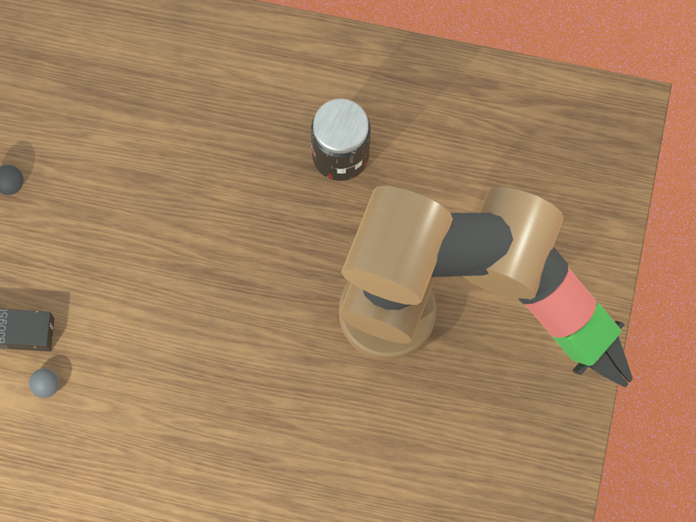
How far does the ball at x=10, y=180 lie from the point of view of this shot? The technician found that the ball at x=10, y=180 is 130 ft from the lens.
130 ft can't be right. It looks like about 8.4 ft.

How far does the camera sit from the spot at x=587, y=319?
Approximately 7.7 ft.

